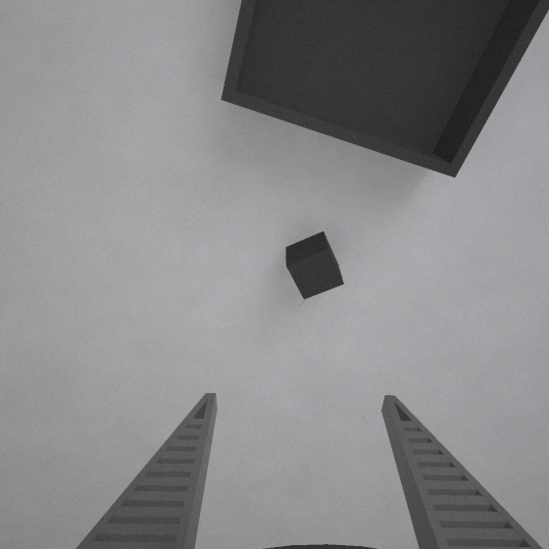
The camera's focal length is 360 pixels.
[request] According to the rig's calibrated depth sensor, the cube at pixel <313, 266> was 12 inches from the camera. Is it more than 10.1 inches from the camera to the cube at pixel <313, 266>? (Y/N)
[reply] Y
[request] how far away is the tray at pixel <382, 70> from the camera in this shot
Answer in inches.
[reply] 10.3 inches
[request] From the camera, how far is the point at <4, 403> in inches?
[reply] 17.8 inches
